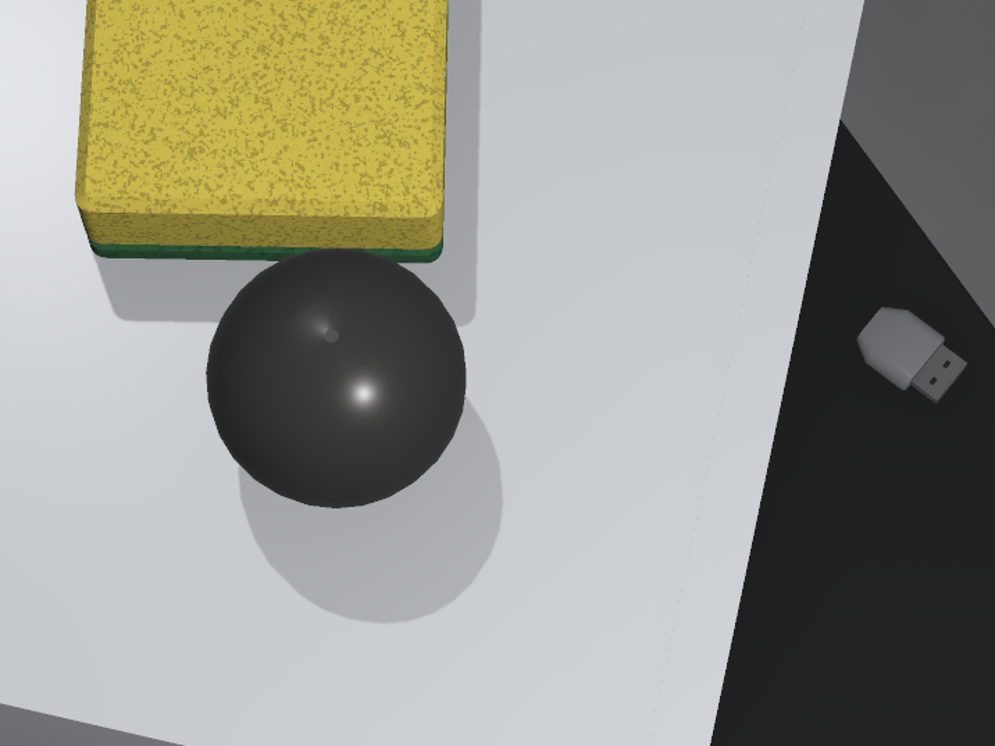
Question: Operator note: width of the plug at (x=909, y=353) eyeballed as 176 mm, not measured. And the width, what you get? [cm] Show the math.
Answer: Distance from the camera ~ 83.9 cm
Endpoints: (890, 379), (929, 327)
Size in the image = sqrt((929 - 890)**2 + (379 - 327)**2) = 65 px
Focal length ~ 3050 px
Real size = distance from the camera * size in the image / focal length = 83.9 * 65 / 3050 = 1.8 cm
